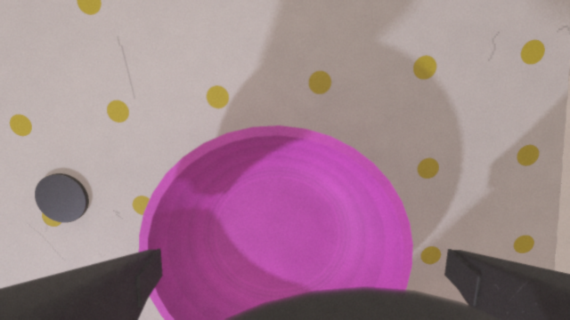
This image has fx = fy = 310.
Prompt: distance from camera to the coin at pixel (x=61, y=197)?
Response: 11.9 centimetres

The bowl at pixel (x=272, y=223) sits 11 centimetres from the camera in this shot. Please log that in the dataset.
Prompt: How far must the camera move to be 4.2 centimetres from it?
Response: 6.8 centimetres

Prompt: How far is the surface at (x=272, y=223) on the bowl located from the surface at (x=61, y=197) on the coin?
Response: 7.6 centimetres

